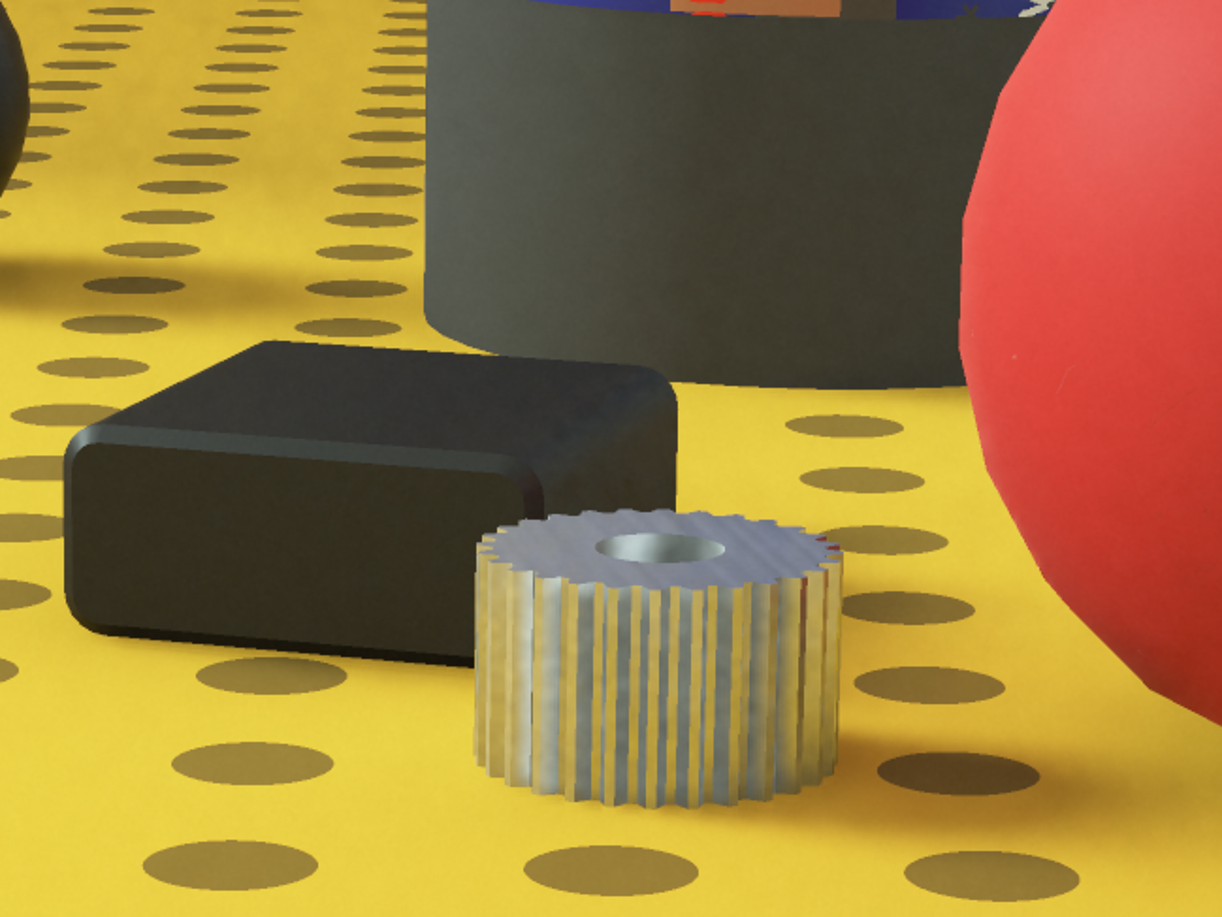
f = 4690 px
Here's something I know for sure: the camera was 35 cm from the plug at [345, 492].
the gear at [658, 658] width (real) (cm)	2.5
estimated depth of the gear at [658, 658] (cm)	31.2
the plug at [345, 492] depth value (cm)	35
